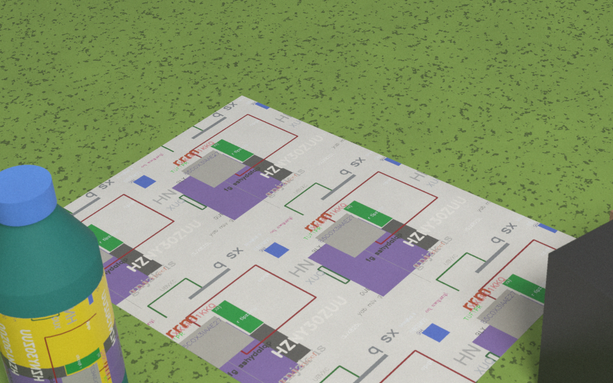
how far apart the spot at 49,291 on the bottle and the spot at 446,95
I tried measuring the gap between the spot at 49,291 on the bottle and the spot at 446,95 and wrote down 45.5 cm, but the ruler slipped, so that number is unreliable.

Approximately 38.6 cm.

